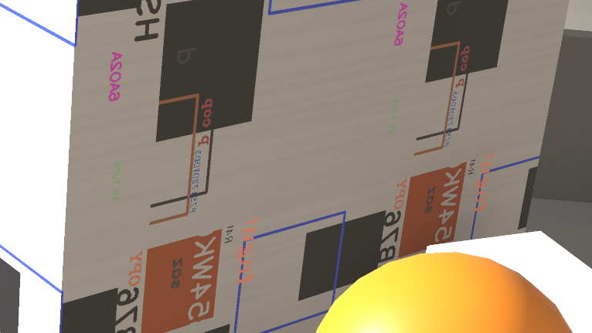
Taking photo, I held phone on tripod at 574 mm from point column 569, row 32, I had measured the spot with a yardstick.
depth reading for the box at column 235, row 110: 399 mm
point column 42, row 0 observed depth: 362 mm
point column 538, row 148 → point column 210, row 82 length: 152 mm
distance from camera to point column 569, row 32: 574 mm
